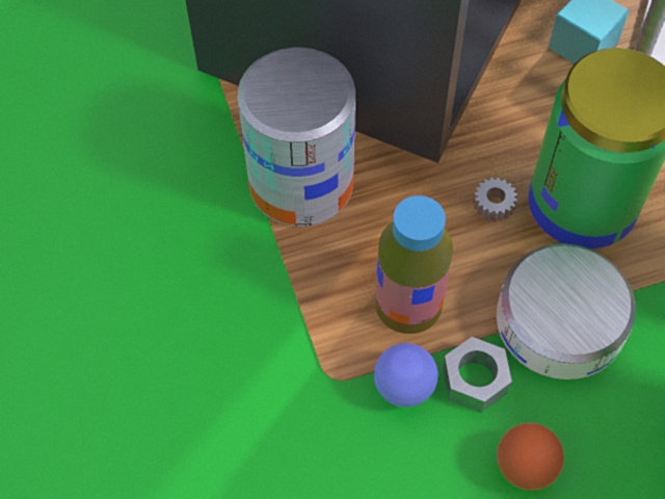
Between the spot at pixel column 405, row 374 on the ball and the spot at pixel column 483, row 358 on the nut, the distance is 6.4 cm.
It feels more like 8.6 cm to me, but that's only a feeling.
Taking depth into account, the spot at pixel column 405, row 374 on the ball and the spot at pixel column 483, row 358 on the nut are 6.4 cm apart.
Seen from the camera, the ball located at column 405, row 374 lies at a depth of 65.4 cm.
